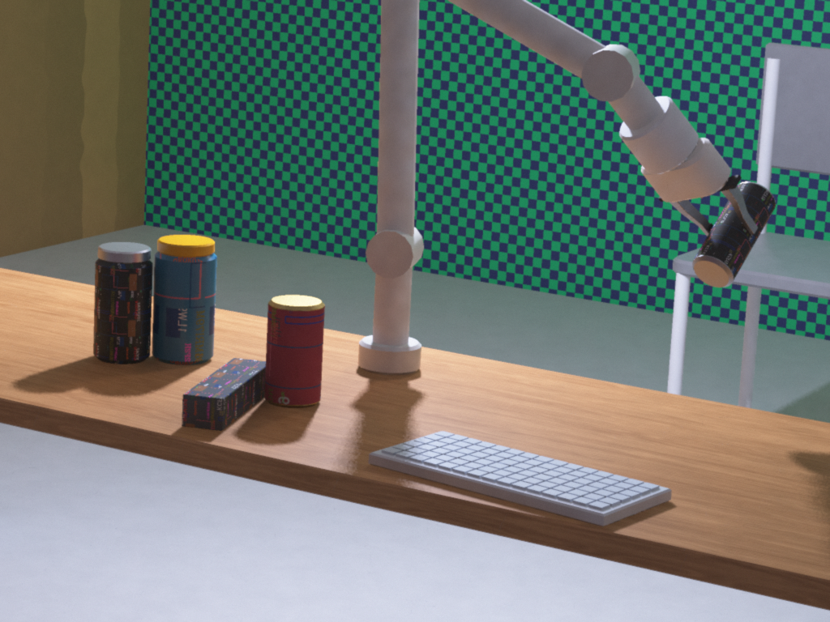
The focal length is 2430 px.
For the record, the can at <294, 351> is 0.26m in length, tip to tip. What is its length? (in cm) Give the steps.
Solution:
Physical size = 26.0 cm (given)
No estimate is needed, so the answer is 26.0 cm.
